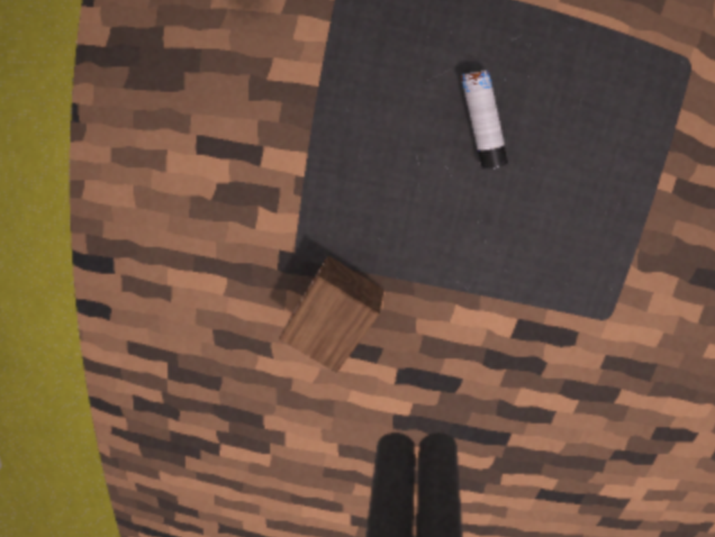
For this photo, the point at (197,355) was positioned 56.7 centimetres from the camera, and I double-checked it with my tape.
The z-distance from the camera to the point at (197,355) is 56.7 centimetres.
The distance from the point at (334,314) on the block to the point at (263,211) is 12.1 centimetres.
